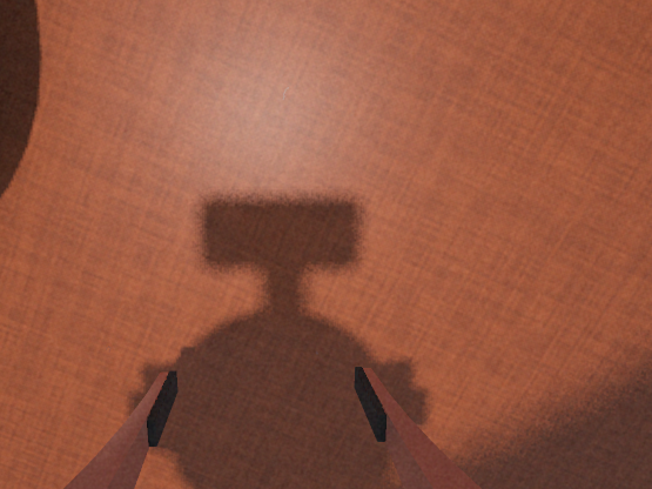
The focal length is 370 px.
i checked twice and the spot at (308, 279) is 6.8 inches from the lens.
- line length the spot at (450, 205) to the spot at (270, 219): 3.2 inches.
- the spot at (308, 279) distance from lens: 6.8 inches.
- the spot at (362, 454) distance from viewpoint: 7.7 inches.
